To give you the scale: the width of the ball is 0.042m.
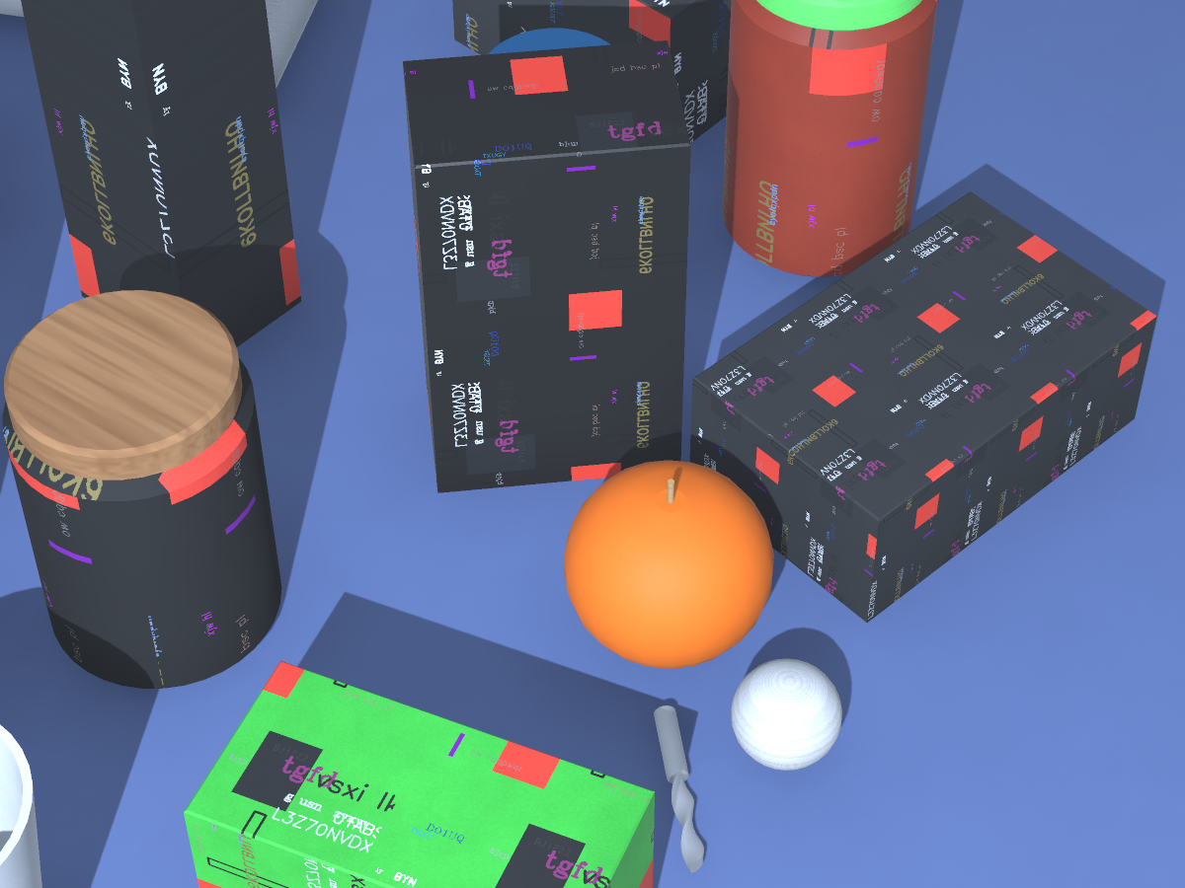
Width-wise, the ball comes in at 0.042m.
